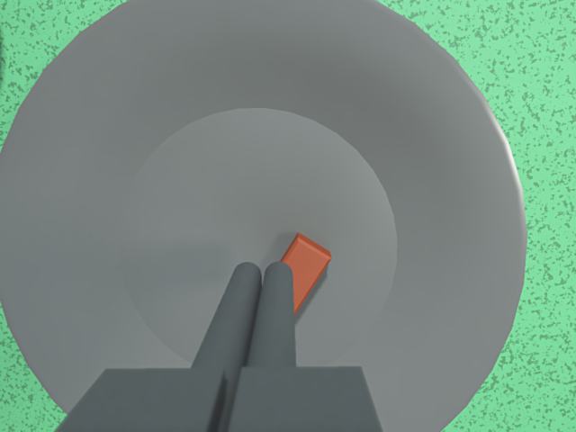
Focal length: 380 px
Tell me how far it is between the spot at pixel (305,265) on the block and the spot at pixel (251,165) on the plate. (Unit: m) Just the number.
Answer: 0.055
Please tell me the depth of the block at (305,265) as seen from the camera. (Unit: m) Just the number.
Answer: 0.176
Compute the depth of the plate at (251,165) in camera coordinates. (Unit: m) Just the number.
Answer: 0.186
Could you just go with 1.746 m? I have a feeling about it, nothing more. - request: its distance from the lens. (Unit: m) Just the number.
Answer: 0.186
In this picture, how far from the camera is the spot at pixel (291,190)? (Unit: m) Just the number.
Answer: 0.187
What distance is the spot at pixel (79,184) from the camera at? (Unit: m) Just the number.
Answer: 0.184
